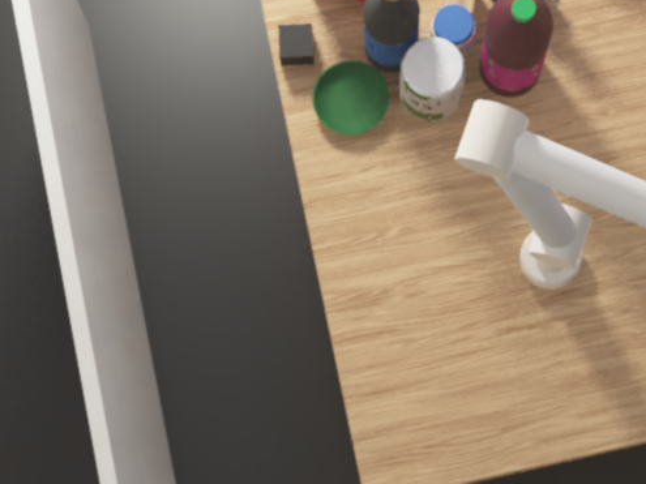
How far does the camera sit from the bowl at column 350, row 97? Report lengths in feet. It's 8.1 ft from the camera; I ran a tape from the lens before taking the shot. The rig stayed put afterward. 8.1 ft
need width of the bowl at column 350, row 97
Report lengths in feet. 0.3 ft
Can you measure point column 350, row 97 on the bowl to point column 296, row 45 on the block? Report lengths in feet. 0.3 ft
